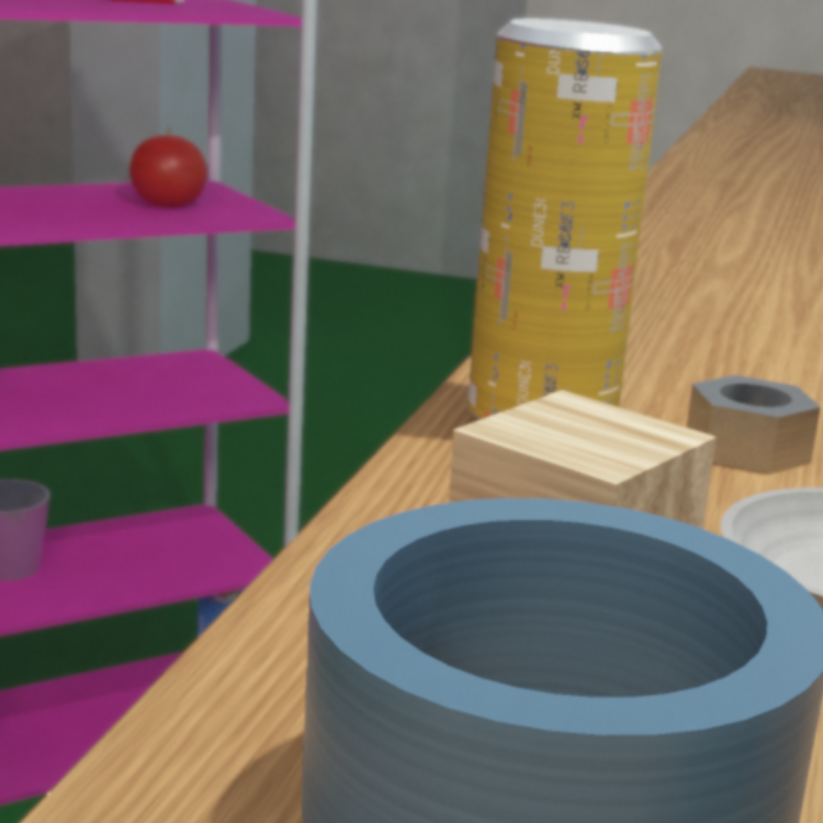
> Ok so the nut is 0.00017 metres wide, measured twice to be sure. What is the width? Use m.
It looks closer to 0.043 metres, so I'd double-check that 0.00017 metres.
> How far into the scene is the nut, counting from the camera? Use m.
0.497 metres.
